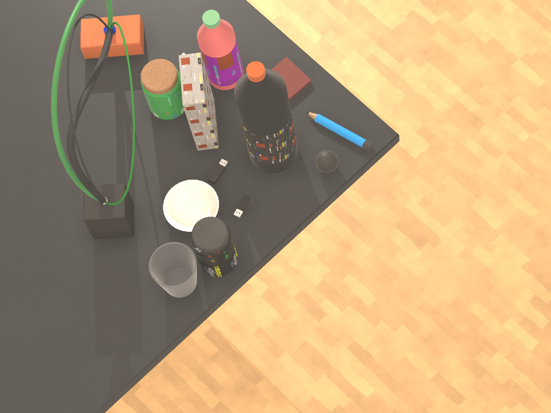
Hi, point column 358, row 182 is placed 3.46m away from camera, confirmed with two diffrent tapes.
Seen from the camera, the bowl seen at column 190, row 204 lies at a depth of 2.75m.
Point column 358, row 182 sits 3.46m from the camera.
